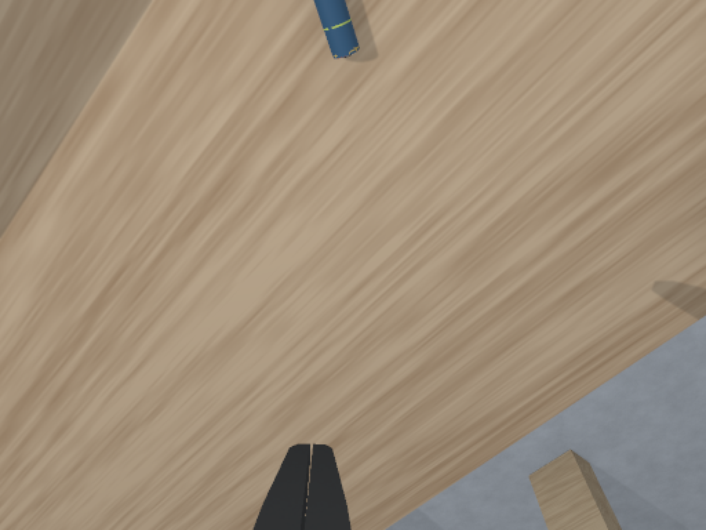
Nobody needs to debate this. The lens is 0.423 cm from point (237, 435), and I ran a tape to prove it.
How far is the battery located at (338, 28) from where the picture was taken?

0.256 m

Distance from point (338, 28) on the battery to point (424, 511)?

1.731 m

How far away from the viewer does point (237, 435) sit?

That 0.423 cm doesn't fit this picture. I'd estimate 0.423 m.

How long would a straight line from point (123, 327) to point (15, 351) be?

0.08 m

